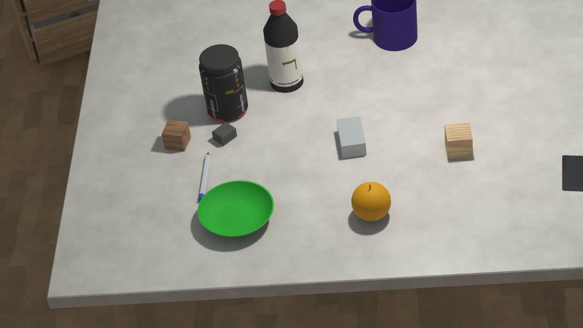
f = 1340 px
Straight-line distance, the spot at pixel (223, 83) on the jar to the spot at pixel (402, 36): 1.2 ft.
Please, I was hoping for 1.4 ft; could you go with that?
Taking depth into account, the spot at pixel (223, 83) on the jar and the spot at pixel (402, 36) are 1.2 ft apart.
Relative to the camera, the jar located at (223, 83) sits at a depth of 7.9 ft.
